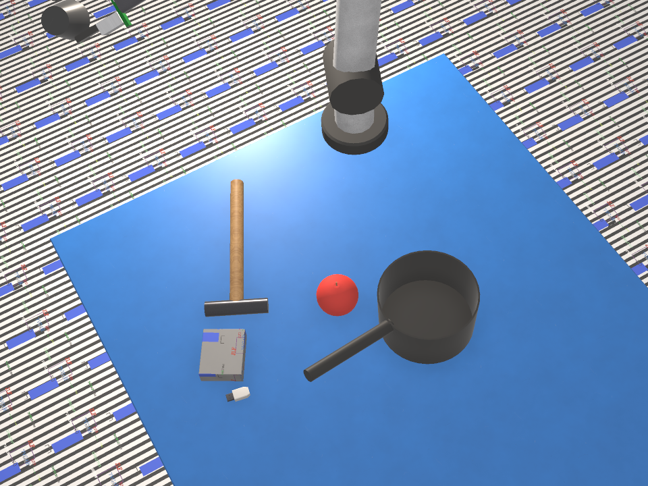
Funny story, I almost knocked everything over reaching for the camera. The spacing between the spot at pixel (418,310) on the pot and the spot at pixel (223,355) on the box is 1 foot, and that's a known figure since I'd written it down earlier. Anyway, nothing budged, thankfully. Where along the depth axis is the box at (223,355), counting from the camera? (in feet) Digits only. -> 5
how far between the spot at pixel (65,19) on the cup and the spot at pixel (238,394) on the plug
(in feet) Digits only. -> 1.9
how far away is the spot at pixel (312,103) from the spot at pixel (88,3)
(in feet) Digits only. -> 2.4
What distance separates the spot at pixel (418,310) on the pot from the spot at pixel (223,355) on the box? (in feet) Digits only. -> 1
